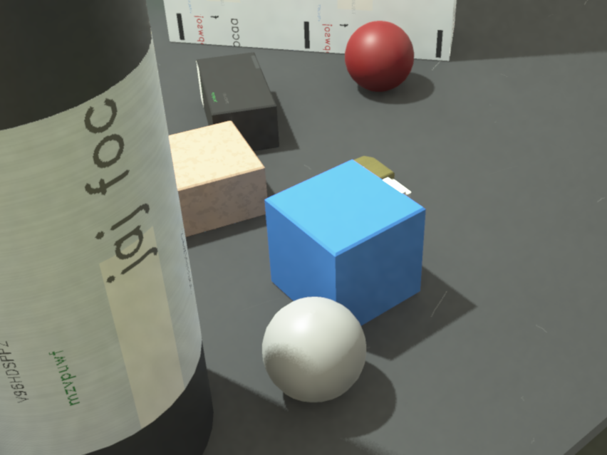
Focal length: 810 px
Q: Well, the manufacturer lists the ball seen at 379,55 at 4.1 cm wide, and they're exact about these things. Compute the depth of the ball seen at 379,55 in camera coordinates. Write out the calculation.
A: True size ≈ 4.1 cm (your figure)
Endpoints: (354, 81), (404, 31)
Apparent size = √((404 - 354)² + (81 - 31)²) = 71 px
Depth = focal length · true size / apparent size = 810 · 4.1 / 71 = 46.8 cm
